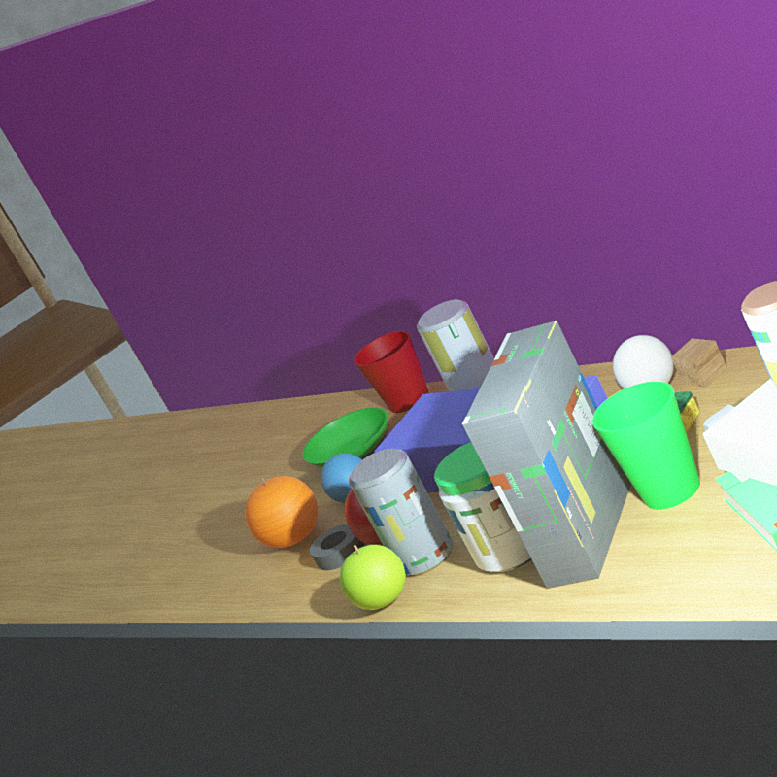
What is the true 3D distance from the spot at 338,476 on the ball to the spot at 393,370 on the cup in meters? 0.2
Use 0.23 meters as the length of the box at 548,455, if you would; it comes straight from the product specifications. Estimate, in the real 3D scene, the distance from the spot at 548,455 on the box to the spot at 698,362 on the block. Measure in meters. 0.33
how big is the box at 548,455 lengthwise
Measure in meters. 0.23
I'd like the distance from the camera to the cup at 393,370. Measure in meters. 2.19
